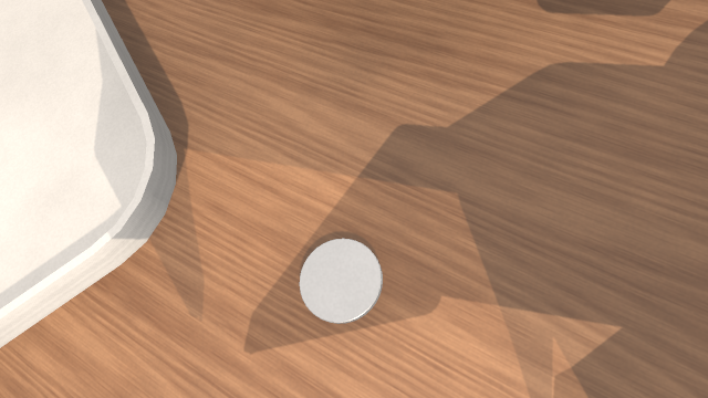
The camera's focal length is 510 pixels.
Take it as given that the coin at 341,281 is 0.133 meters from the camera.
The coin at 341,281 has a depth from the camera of 0.133 meters.
